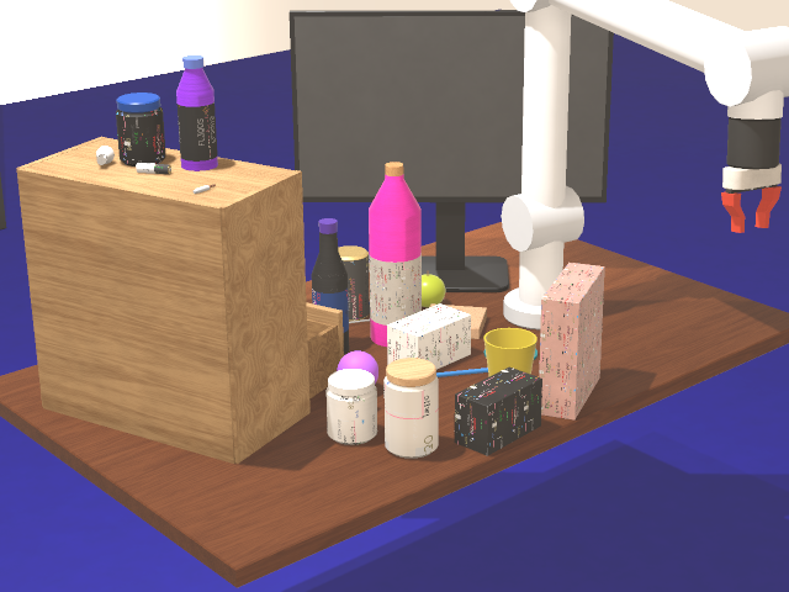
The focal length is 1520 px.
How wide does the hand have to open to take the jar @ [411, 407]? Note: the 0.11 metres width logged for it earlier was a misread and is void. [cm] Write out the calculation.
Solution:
Distance ≈ 219.6 cm
Opposite edges: (385, 408), (438, 408)
Span in the image = 438 - 385 = 53 px
Actual span = distance * span in the image / focal length = 219.6 * 53 / 1520 = 7.7 cm
